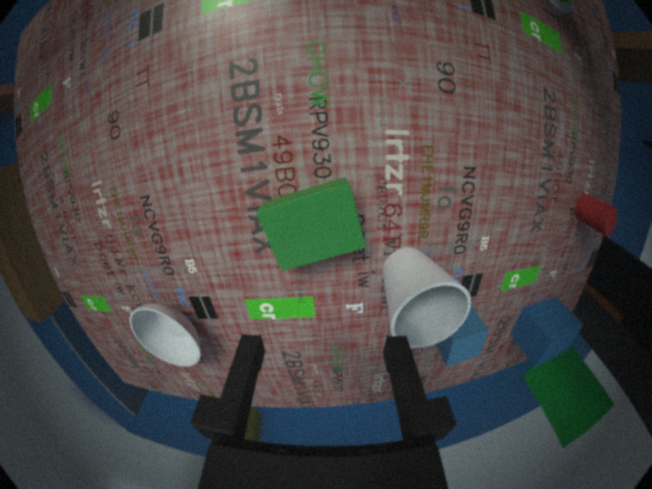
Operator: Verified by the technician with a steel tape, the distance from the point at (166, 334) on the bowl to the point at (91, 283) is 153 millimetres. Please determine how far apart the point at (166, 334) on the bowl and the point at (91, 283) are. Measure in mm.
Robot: 153 millimetres
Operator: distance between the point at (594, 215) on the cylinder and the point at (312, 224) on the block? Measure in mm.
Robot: Approximately 372 millimetres
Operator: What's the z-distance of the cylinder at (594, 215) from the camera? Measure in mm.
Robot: Approximately 182 millimetres
